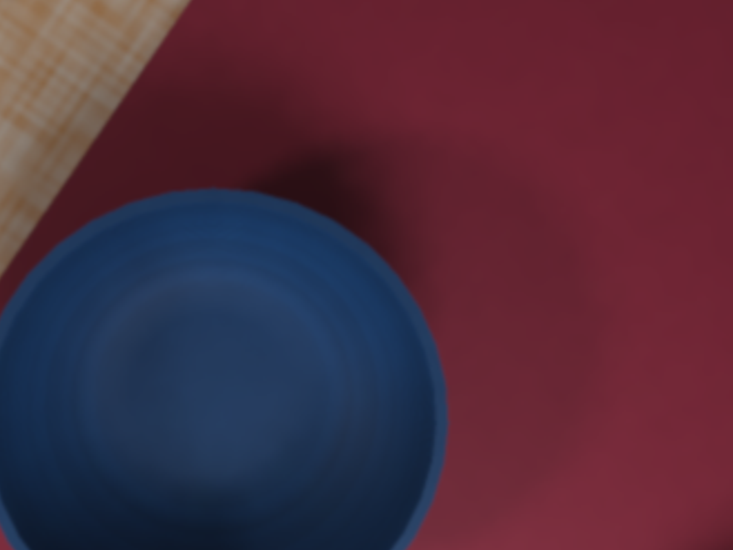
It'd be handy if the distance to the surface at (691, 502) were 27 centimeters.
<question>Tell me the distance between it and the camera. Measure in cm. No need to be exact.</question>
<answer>Looks like 28 centimeters.</answer>
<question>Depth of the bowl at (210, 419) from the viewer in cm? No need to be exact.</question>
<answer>24 centimeters or so.</answer>
